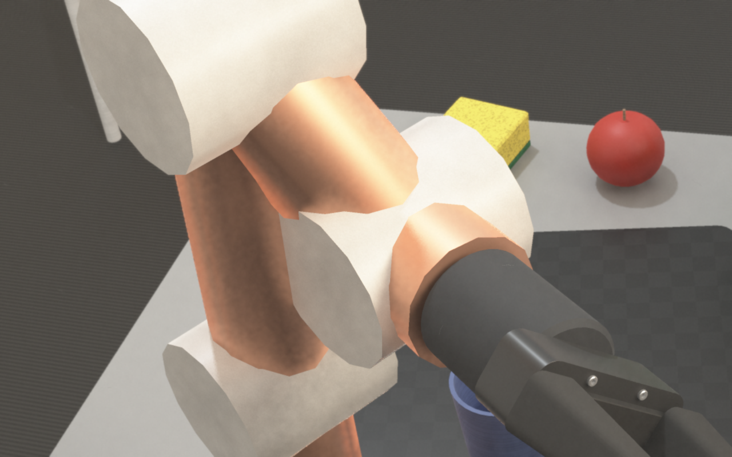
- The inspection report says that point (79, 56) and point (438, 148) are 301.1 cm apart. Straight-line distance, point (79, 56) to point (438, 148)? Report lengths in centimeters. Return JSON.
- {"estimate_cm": 301.1}
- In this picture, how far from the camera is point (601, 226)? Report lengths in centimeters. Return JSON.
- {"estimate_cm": 148.4}
